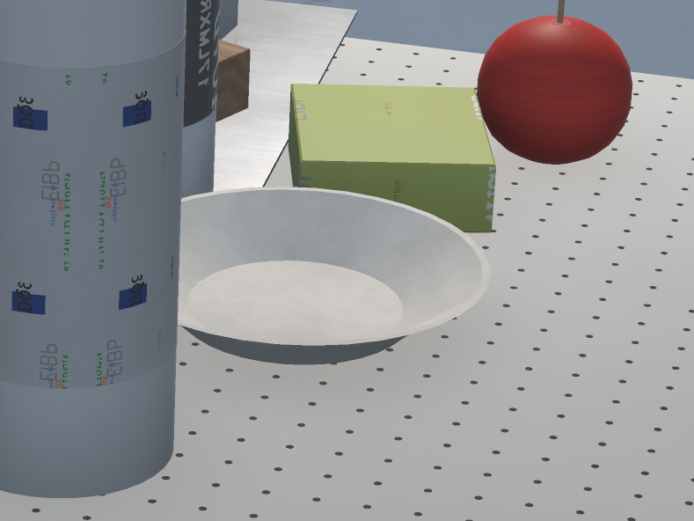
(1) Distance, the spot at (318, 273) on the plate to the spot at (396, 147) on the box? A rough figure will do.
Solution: Approximately 8cm.
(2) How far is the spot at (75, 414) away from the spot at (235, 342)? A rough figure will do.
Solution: It's about 10cm.
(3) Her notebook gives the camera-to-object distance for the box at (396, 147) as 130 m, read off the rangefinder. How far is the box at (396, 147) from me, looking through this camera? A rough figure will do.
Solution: About 127cm, going by the photo. Is 130 m a typo?
